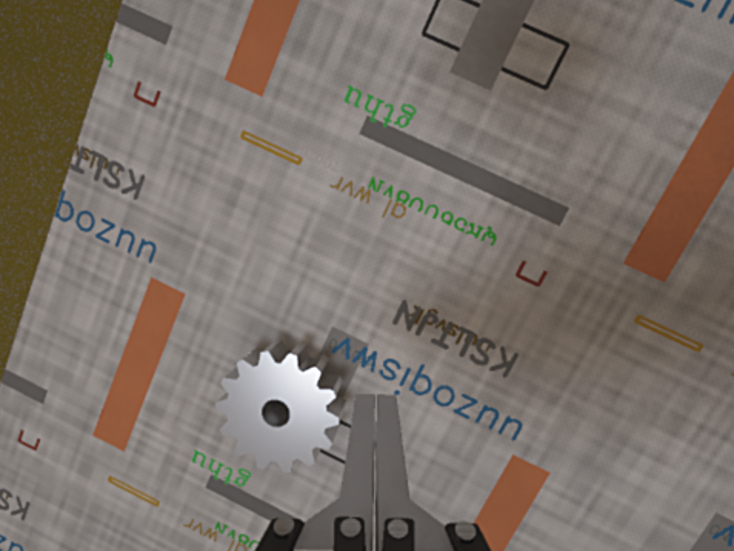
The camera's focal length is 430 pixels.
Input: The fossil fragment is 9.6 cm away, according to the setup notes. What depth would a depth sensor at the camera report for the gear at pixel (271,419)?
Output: 20.1 cm from the camera.
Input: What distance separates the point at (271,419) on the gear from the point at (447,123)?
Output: roughly 15.6 cm
